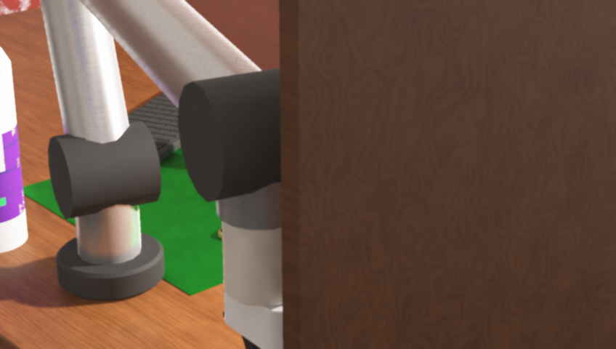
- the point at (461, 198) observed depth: 1035 mm
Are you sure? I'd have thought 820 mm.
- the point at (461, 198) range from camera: 1035 mm
